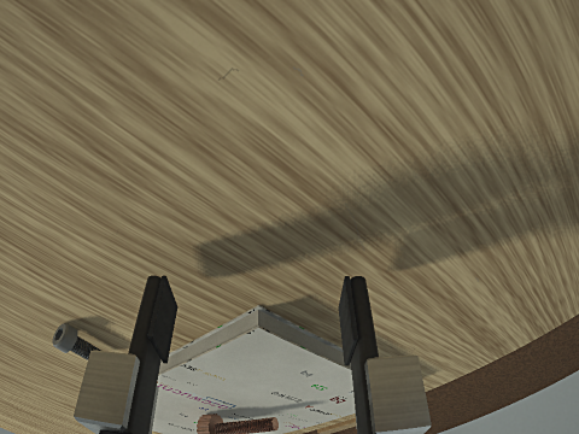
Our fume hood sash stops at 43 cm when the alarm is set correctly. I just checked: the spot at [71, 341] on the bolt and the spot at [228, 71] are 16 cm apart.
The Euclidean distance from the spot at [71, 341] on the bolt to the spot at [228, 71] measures 16 cm.
